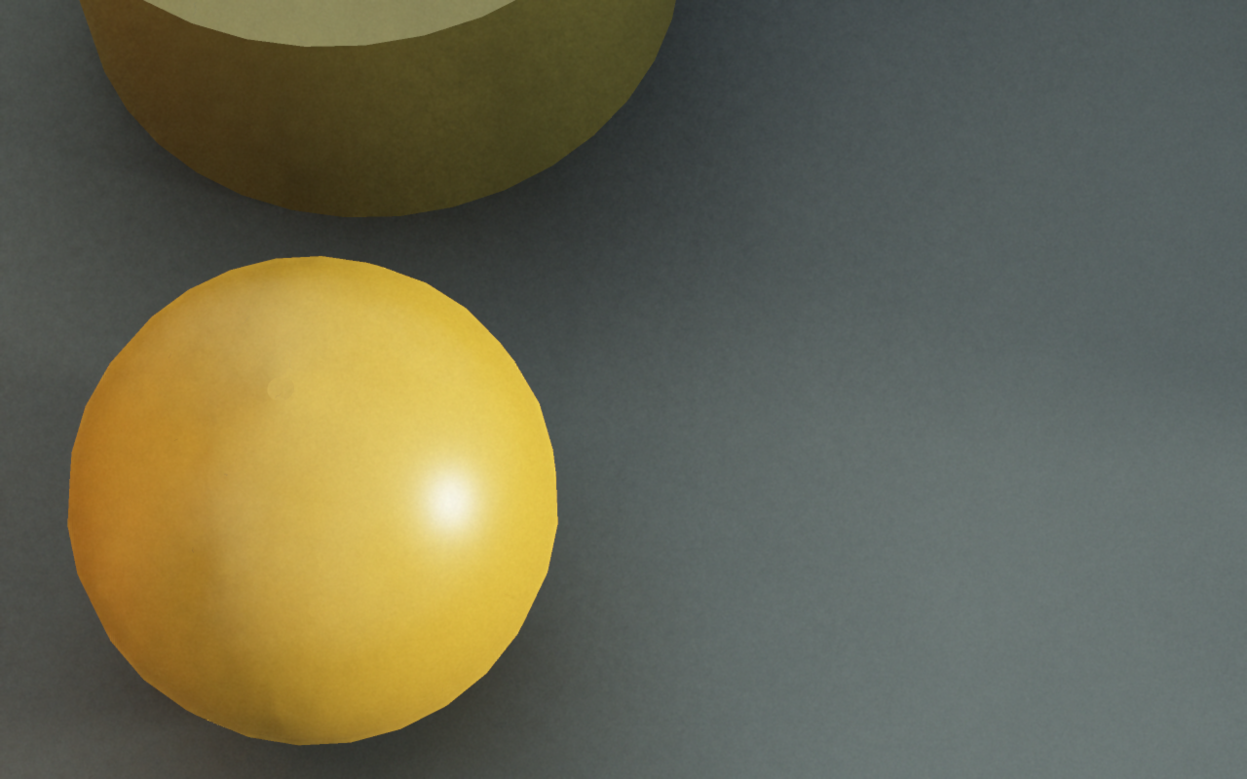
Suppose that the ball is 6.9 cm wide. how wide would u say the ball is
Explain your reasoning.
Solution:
True size ≈ 6.9 cm (as stated)
No estimate is needed, so the answer is 6.9 cm.
